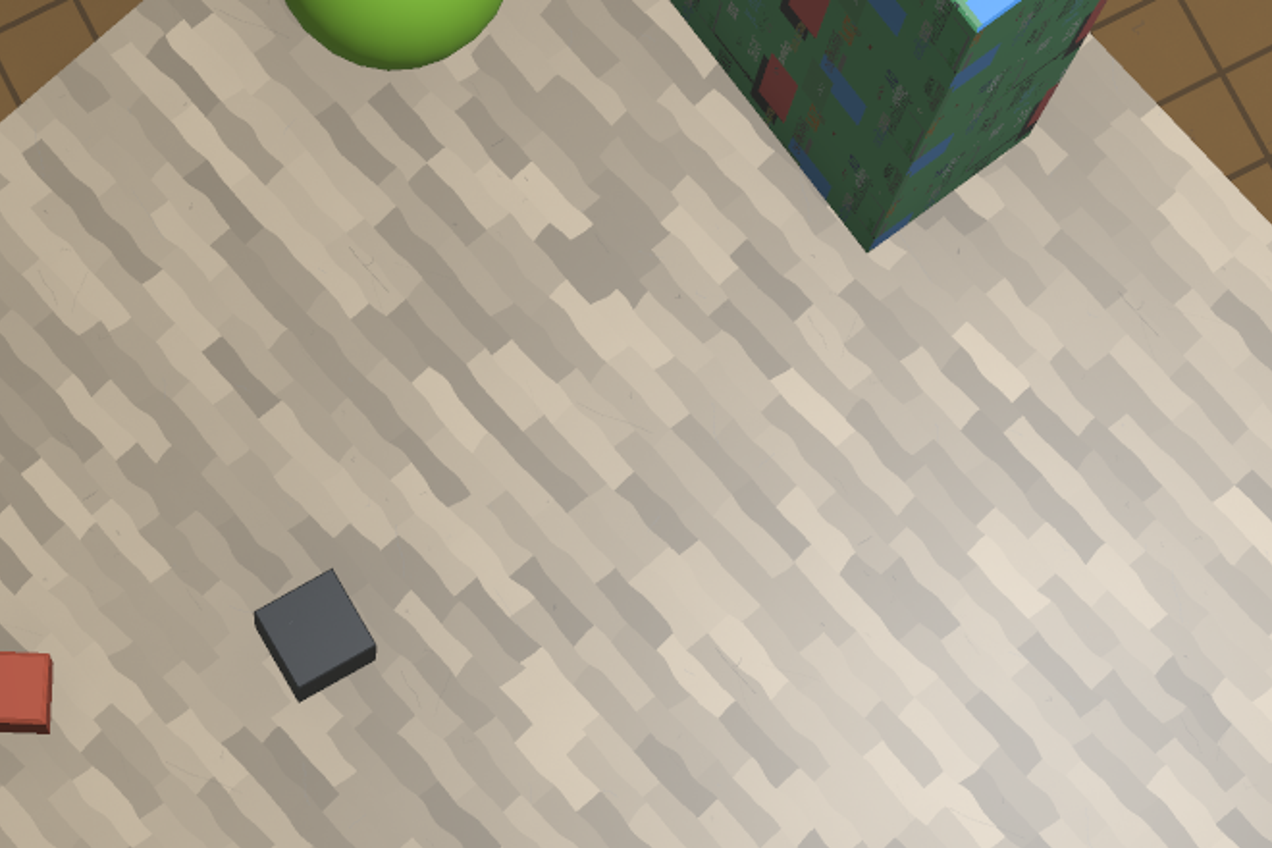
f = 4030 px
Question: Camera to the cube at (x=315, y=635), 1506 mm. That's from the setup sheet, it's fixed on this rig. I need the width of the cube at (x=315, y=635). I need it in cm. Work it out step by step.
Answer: Depth = 150.6 cm (from the question)
Edges: (273, 659), (357, 611)
Span in pixels = sqrt((357 - 273)**2 + (659 - 611)**2) = 97 px
True span = depth * span in pixels / focal length = 150.6 * 97 / 4030 = 3.6 cm
